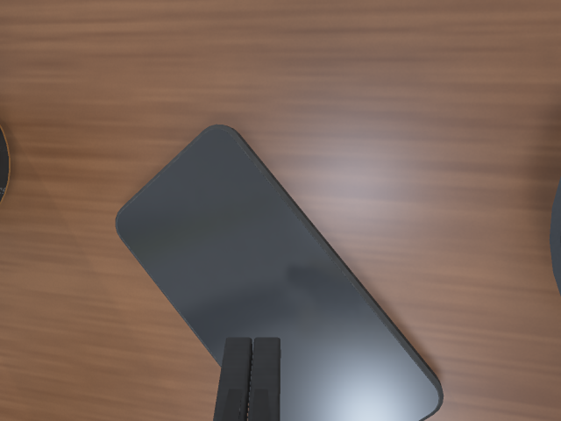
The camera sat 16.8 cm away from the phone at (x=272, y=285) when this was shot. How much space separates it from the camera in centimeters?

16.8

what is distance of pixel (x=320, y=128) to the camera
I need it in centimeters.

16.6

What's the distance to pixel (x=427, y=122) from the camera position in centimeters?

15.8

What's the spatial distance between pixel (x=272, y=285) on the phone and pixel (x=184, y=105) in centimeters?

8.3

